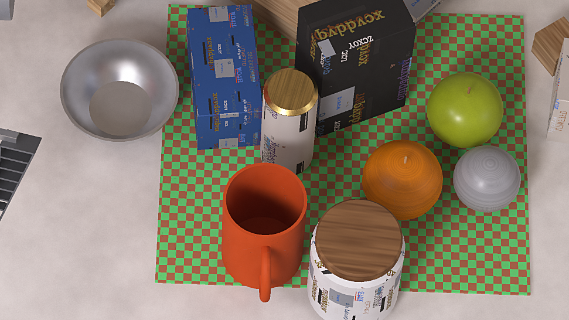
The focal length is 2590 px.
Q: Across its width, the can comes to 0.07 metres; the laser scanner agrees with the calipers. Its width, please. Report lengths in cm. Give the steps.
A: Actual size = 7.0 cm (your figure)
Answer: 7.0 cm
